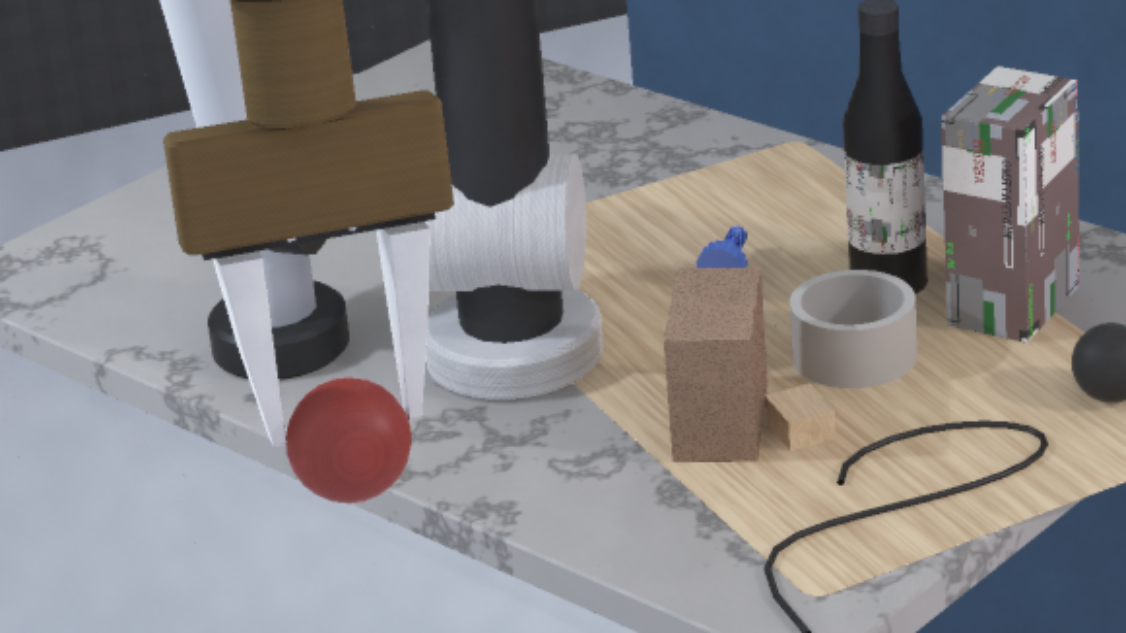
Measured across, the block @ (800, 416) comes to 0.05 meters.
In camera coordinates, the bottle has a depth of 2.22 meters.
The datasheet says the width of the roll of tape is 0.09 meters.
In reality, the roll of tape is 0.09 meters wide.
